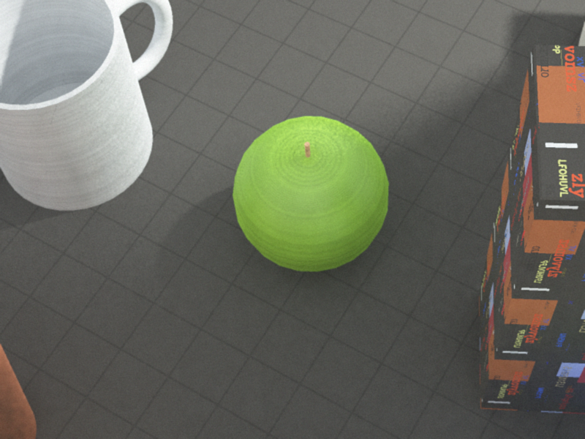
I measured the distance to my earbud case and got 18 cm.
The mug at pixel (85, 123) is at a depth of 56 cm.
